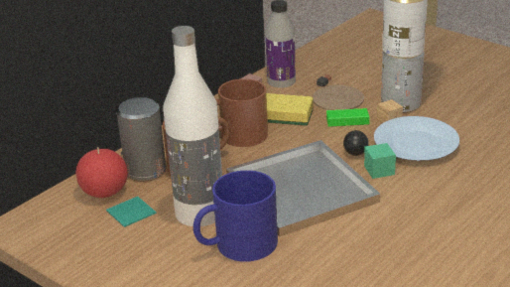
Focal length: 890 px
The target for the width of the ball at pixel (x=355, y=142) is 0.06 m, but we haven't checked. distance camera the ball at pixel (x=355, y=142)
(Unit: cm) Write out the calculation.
Real span: about 4.1 cm
Opposite edges: (347, 151), (364, 134)
Apparent span = sqrt((364 - 347)^2 + (151 - 134)^2) = 24 px
Distance = focal length * real span / apparent span = 890 * 4.1 / 24 = 152.0 cm
